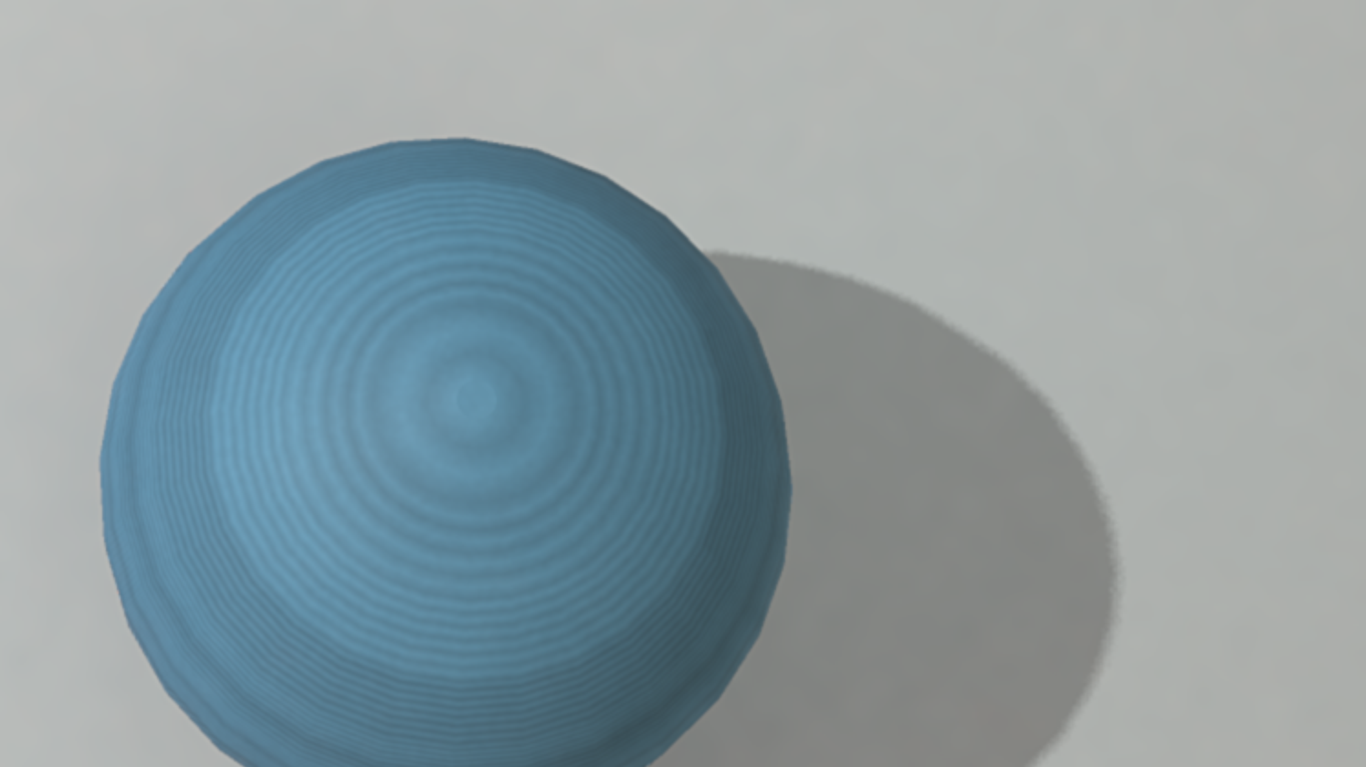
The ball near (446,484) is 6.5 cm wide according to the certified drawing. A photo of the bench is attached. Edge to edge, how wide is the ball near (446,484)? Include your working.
Actual size = 6.5 cm (as stated)
There's nothing to calculate: the width is 6.5 cm.
